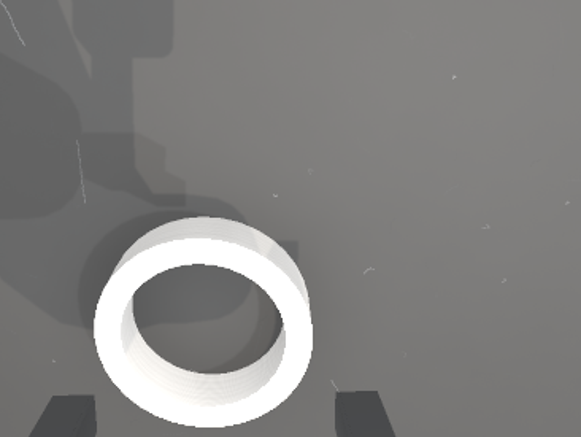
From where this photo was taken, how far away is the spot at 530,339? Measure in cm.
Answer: roughly 29.7 cm
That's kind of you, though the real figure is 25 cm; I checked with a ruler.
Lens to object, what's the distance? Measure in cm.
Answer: 25 cm
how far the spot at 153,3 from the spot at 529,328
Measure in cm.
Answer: roughly 19.5 cm
